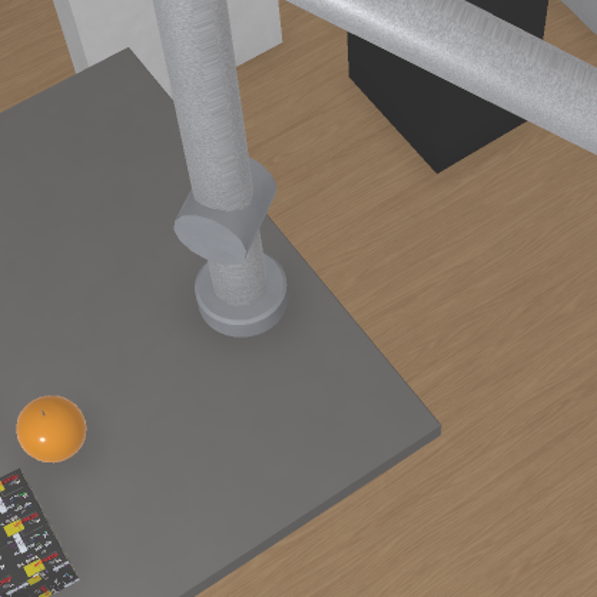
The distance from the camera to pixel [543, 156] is 2.72 meters.
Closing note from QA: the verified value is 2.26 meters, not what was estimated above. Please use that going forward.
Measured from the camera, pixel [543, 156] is 2.26 meters away.
